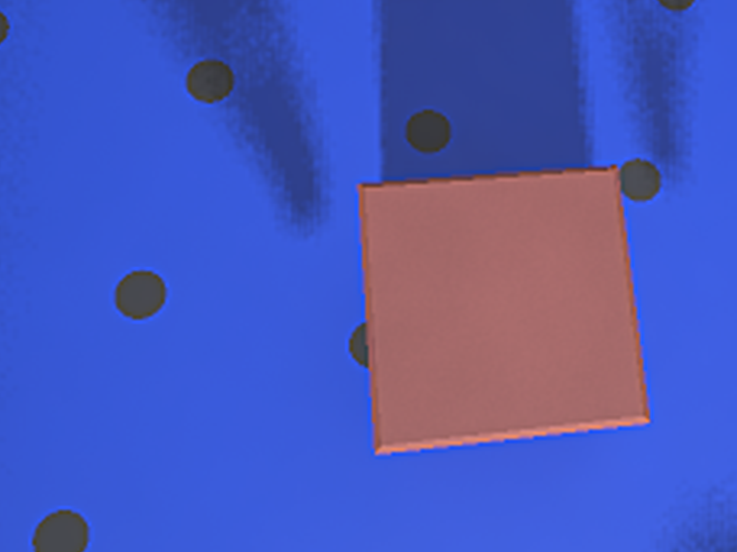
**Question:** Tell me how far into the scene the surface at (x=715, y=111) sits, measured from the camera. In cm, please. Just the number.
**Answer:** 20.1

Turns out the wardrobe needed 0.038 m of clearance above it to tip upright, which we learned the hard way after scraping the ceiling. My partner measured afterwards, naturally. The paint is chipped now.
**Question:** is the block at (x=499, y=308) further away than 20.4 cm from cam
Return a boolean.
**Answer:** false

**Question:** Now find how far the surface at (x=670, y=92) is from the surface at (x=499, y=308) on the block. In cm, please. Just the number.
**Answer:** 9.5

